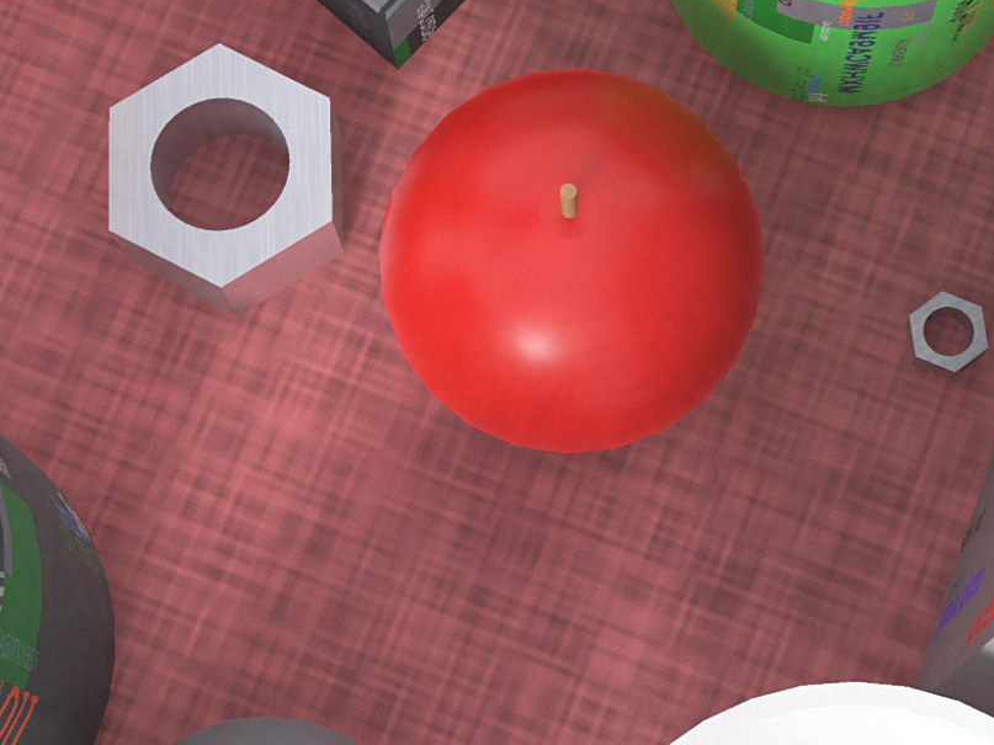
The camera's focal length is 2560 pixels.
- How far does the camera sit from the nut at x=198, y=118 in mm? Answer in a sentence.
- The nut at x=198, y=118 sits 454 millimetres from the camera.
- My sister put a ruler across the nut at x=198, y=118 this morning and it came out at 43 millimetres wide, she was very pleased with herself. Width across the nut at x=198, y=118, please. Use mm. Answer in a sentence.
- Width-wise, the nut at x=198, y=118 comes in at 43 millimetres.
